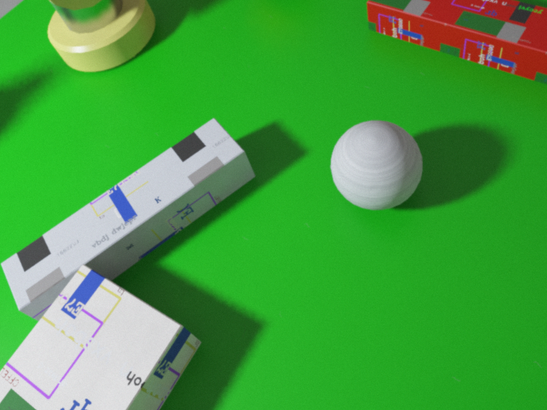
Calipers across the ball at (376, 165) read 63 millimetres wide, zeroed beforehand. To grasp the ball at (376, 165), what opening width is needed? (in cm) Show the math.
Physical size: about 6.3 cm, as given
So the width is 6.3 cm.
